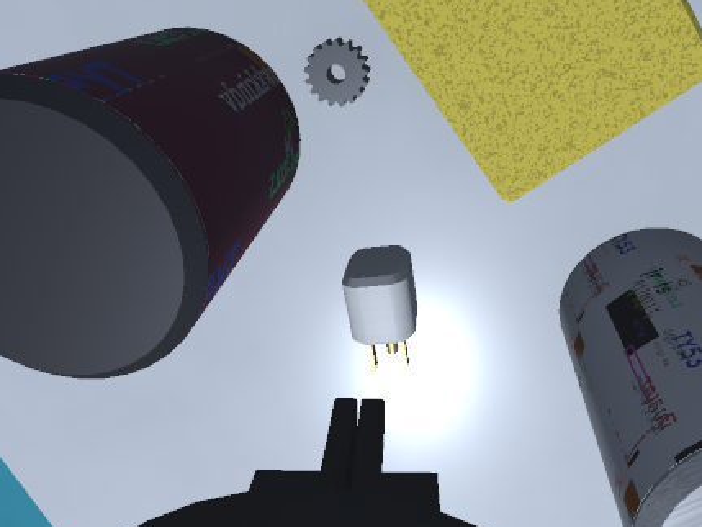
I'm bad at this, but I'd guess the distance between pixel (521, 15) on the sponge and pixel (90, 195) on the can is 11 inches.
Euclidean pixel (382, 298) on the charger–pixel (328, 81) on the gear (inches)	3
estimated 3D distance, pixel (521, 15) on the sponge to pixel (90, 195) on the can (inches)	5
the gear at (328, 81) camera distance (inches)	9
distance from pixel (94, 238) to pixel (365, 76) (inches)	5
